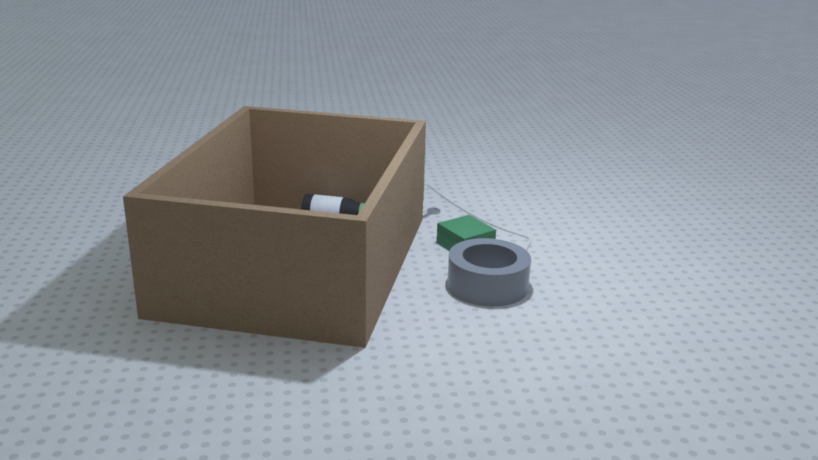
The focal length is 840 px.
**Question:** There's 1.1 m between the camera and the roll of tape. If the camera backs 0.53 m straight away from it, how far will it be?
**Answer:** 1.63 m

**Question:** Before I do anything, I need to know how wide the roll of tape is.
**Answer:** 0.108 m

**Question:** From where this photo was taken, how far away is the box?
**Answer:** 1.248 m

